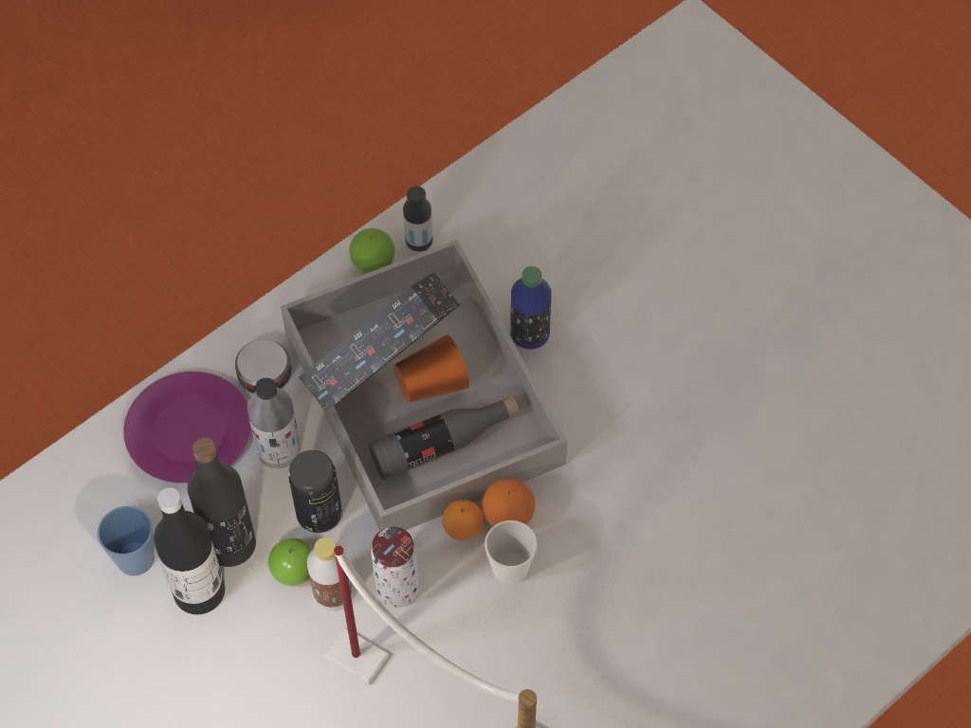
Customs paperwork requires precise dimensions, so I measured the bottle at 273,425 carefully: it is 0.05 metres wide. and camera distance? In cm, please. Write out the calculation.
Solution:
Physical size = 5.0 cm (your figure)
Edges: (251, 427), (294, 418)
Apparent size = sqrt((294 - 251)^2 + (427 - 418)^2) = 44 px
Focal length: about 1920 px
Distance = focal length * physical size / apparent size = 1920 * 5.0 / 44 = 218.2 cm
